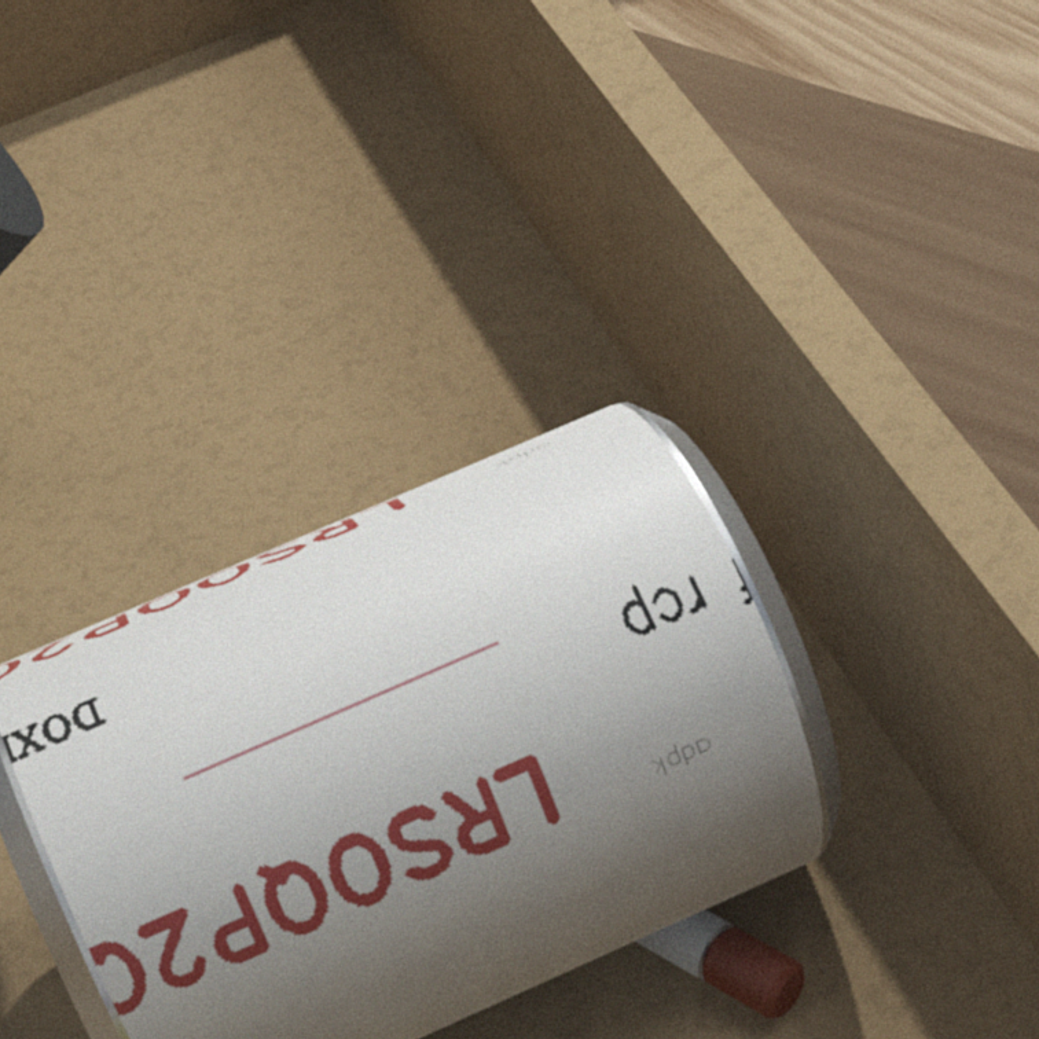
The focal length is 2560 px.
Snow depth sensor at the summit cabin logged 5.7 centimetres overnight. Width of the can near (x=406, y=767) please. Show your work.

Depth ≈ 36.5 cm
Edge pixels: (310, 534), (514, 993)
Span in the image = √((514 - 310)² + (993 - 534)²) = 502 px
Actual span = depth × span in the image / focal length = 36.5 × 502 / 2560 = 7.2 cm
